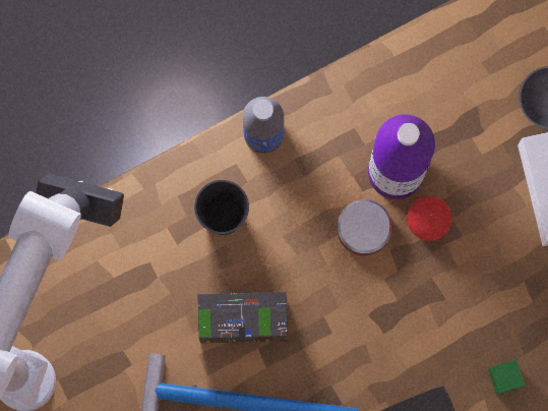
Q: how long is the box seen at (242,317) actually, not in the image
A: I'd put the box seen at (242,317) at 0.13 meters.
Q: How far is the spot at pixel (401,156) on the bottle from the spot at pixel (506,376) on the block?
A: About 0.41 meters.
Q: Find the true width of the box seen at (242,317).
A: 0.07 meters
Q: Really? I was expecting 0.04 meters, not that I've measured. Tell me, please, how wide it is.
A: About 0.07 meters.
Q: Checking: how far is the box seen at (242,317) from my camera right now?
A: 3.09 meters, roughly.
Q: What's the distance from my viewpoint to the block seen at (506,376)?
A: About 3.11 meters.
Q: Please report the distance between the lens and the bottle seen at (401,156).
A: Looks like 2.94 meters.
